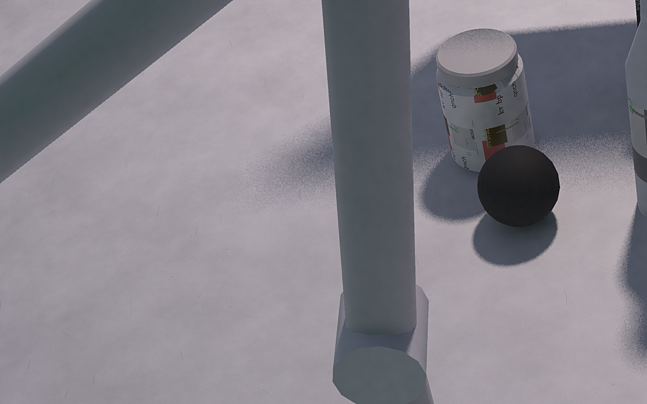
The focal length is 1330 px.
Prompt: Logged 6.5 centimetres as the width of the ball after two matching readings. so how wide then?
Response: In reality, the ball is 6.5 centimetres wide.

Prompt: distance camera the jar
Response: Measured from the camera, the jar is 109.7 centimetres away.

